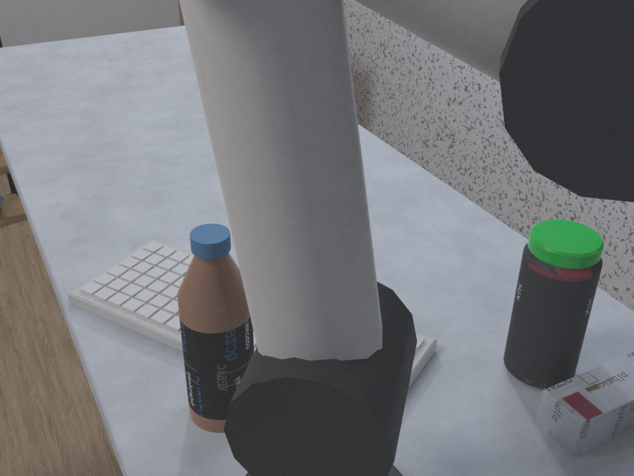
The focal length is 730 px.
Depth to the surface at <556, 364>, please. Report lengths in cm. about 64.2cm
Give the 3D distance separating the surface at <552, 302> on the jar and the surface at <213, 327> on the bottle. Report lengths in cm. about 28.1cm
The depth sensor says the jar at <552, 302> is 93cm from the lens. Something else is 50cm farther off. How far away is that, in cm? 143cm
